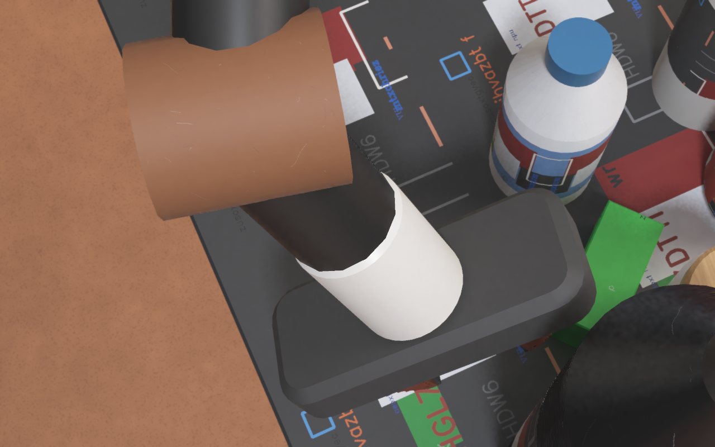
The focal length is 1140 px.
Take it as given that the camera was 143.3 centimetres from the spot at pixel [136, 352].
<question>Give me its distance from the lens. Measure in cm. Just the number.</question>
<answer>143.3</answer>
